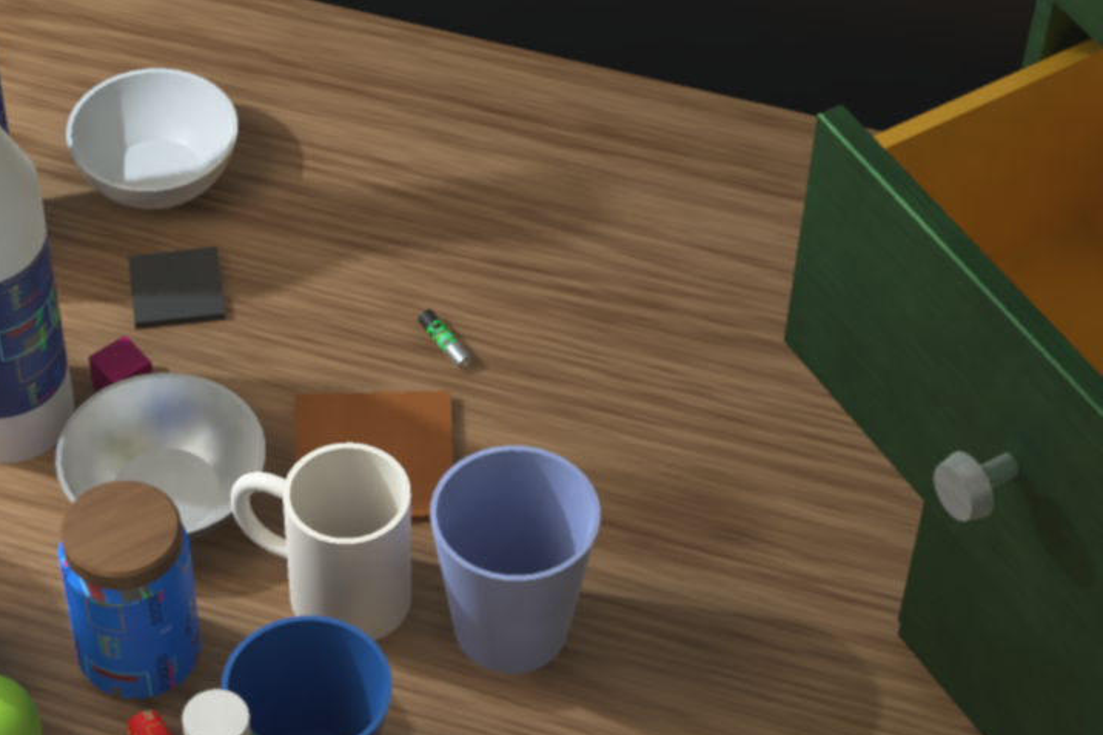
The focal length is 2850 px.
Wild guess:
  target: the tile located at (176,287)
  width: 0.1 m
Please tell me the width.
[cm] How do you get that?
Depth ≈ 169.8 cm
Opposite edges: (131, 292), (220, 283)
Apparent span = √((220 - 131)² + (292 - 283)²) = 89 px
True span = depth × apparent span / focal length = 169.8 × 89 / 2850 = 5.3 cm
